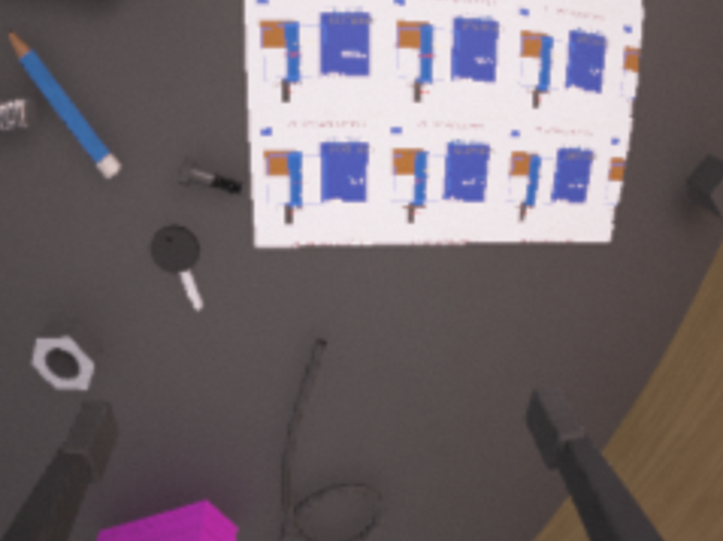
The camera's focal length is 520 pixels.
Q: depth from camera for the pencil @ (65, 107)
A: 21.4 centimetres.
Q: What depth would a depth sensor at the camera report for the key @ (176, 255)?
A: 26.3 centimetres.
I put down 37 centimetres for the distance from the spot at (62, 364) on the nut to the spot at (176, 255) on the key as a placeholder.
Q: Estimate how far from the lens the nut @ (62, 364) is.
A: 28.1 centimetres.
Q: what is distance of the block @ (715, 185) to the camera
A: 25.9 centimetres.
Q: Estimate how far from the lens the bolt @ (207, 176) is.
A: 24 centimetres.
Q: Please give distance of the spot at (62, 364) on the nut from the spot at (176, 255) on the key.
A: 11.2 centimetres.
